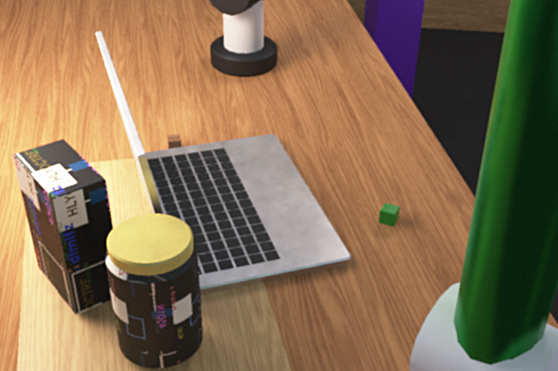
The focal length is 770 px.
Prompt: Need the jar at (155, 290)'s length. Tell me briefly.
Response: Roughly 15.5 cm at its longest.

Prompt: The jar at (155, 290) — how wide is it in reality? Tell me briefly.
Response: Close to 8.5 cm.

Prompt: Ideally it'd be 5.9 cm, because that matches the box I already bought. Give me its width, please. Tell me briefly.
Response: Approximately 8.5 cm.

